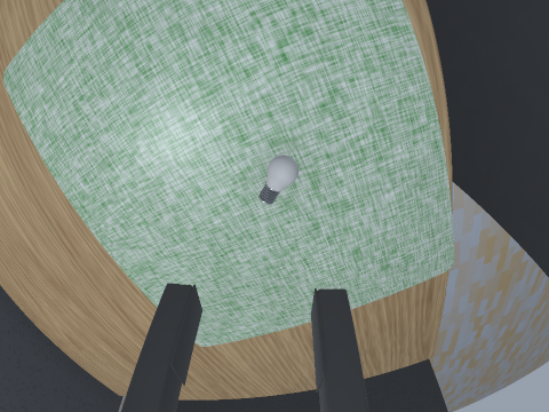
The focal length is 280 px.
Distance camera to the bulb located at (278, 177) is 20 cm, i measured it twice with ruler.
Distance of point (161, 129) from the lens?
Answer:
around 20.4 cm
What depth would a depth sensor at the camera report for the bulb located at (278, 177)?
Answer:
20 cm
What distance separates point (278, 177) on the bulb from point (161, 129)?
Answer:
around 10 cm
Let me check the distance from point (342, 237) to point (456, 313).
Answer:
around 161 cm
